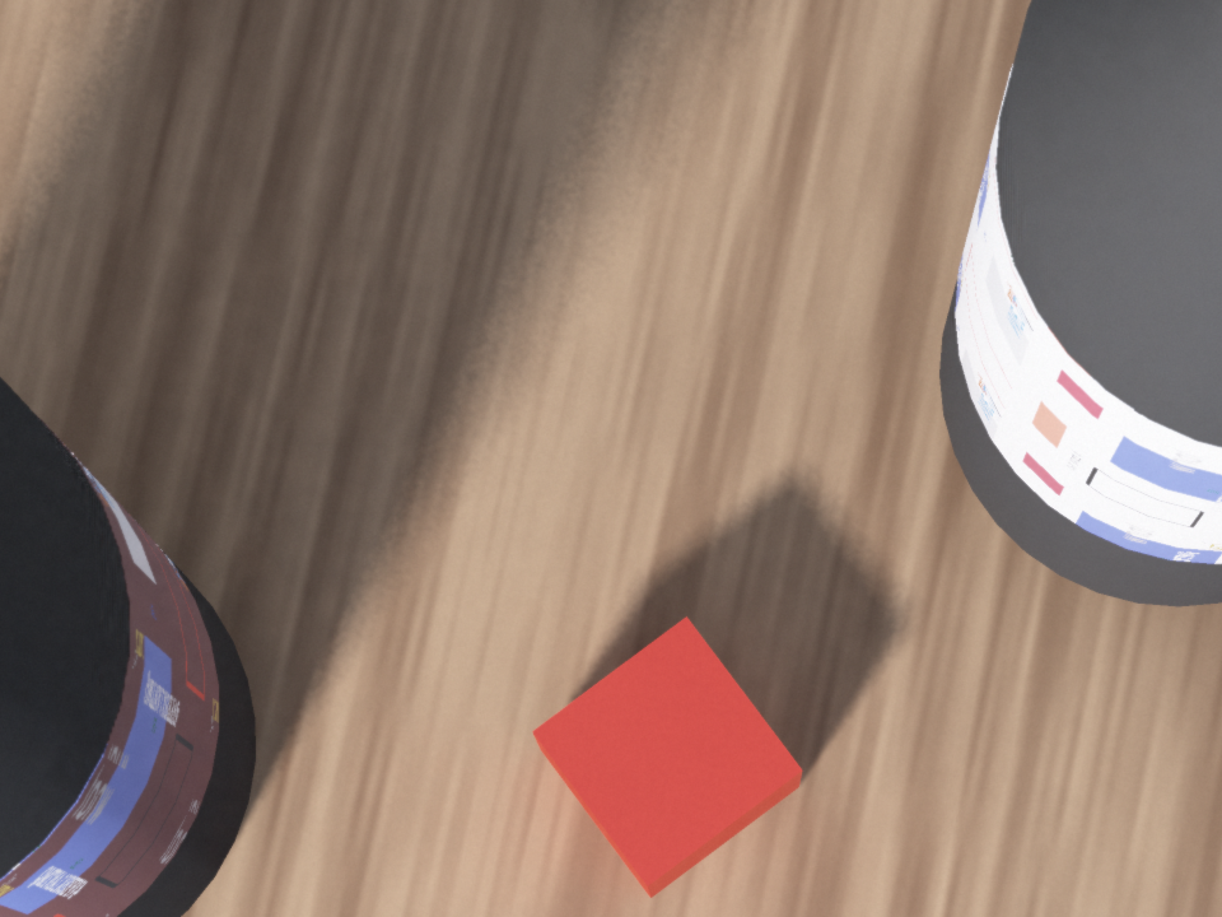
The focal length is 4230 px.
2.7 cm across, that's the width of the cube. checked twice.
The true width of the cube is 2.7 cm.
